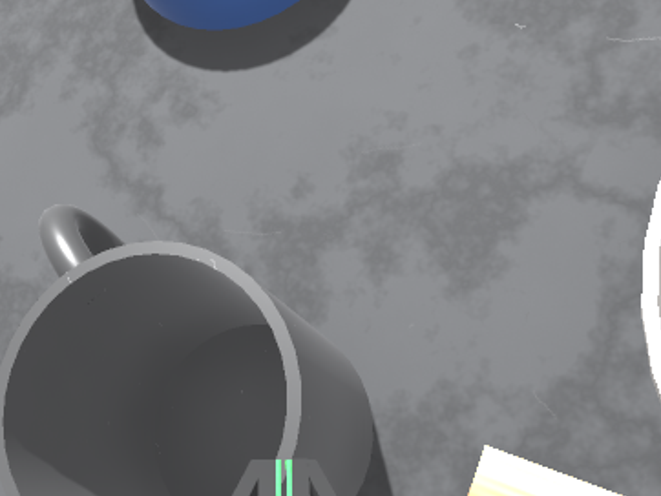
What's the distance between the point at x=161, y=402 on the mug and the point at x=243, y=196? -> Roughly 74 mm in a straight line.
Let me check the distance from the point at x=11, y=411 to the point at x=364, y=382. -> About 105 mm, straight-line.
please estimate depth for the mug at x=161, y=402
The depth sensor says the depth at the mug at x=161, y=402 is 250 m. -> About 247 mm, going by the photo. Is 250 m a typo?
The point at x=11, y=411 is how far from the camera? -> Maybe 173 mm.
